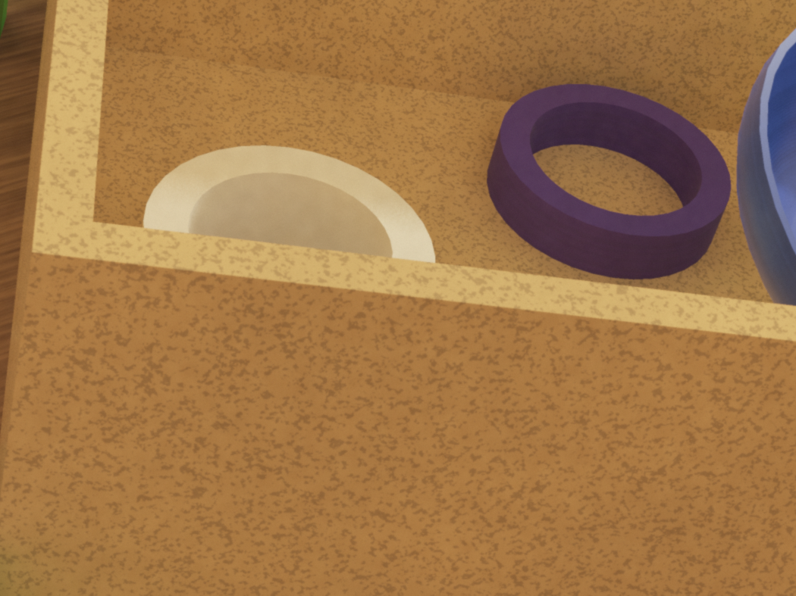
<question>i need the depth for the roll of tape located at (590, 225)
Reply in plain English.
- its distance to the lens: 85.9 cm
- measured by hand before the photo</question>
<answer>It's 85.9 cm, as stated.</answer>
